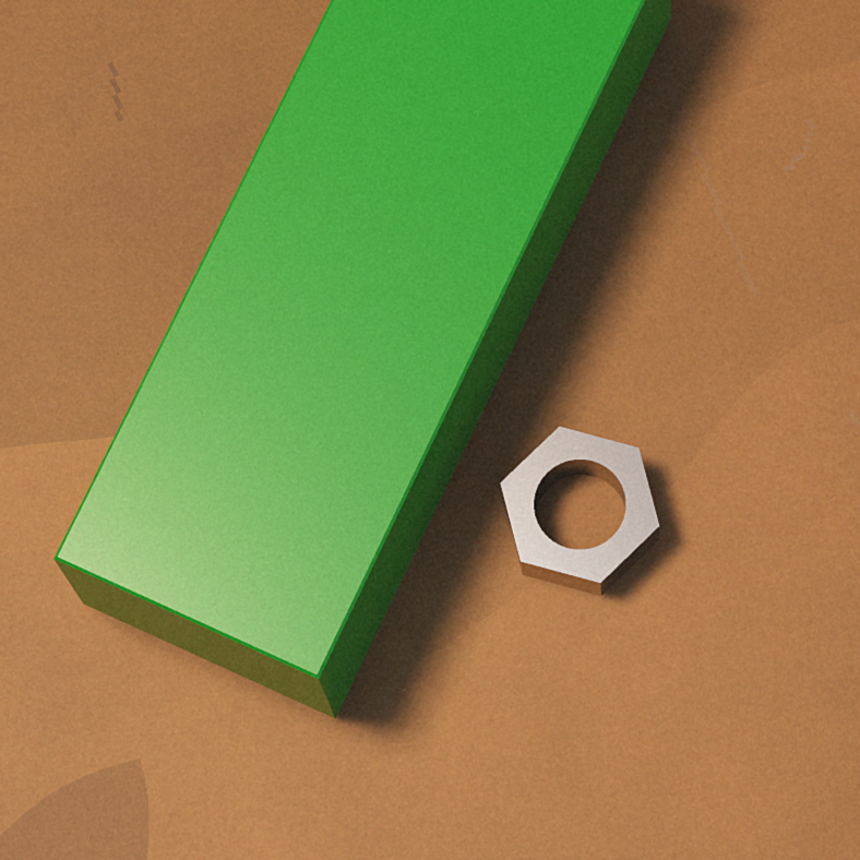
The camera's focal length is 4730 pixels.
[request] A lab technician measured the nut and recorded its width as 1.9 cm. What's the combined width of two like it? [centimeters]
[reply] 3.8 cm
